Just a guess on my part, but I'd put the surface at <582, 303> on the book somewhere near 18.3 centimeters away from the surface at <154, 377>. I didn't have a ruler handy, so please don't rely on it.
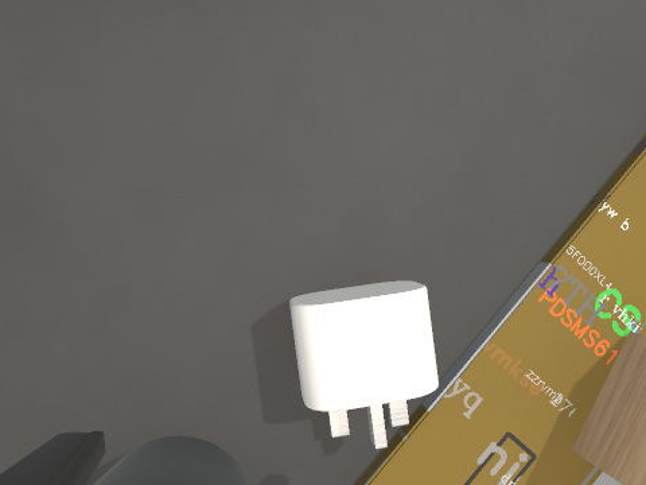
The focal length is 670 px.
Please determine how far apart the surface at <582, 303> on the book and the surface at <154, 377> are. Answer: Measured in 3D, the distance from the surface at <582, 303> on the book to the surface at <154, 377> is 16.1 centimeters.
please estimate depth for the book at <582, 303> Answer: The book at <582, 303> is at a depth of 25.2 centimeters.
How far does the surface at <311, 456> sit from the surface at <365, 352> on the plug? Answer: The distance from the surface at <365, 352> on the plug to the surface at <311, 456> is 6.1 centimeters.
